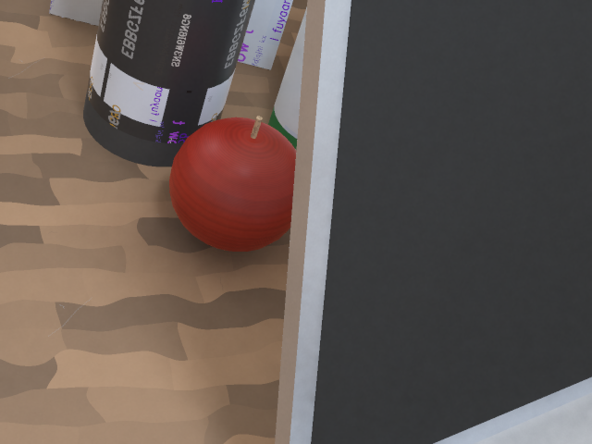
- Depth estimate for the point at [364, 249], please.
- about 323 millimeters
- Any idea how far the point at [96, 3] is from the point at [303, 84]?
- about 287 millimeters
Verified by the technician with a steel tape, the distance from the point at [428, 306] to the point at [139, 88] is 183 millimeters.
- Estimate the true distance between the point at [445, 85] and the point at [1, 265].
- about 207 millimeters
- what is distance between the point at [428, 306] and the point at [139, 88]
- 183 millimeters
